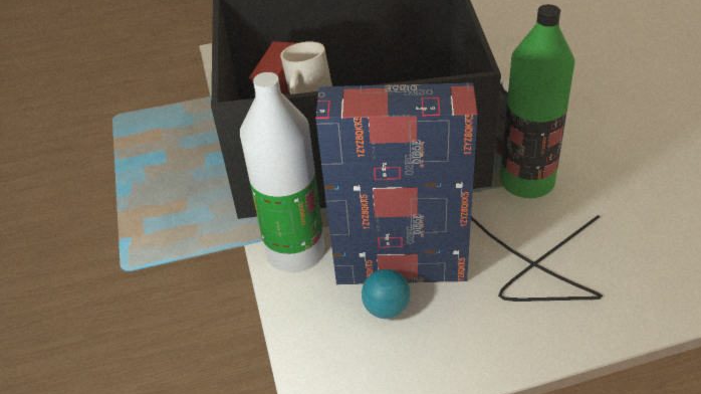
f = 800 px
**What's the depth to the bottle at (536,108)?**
1.118 m

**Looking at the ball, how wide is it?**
0.064 m

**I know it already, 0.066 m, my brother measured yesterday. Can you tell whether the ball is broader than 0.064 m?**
Yes

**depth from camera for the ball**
1.078 m

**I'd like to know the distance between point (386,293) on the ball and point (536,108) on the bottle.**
0.346 m

